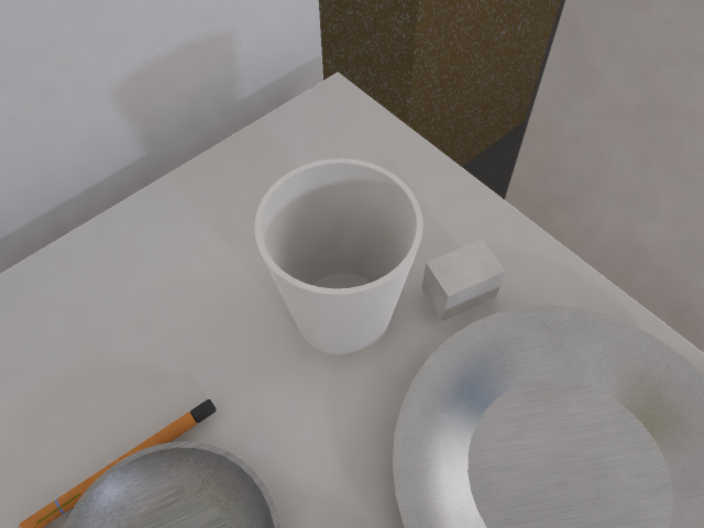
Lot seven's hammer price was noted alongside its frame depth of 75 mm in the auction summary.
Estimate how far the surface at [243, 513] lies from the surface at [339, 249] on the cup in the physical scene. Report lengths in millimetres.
154 mm
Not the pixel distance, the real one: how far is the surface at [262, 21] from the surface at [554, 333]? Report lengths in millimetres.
299 mm
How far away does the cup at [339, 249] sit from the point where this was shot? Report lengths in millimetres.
376 mm
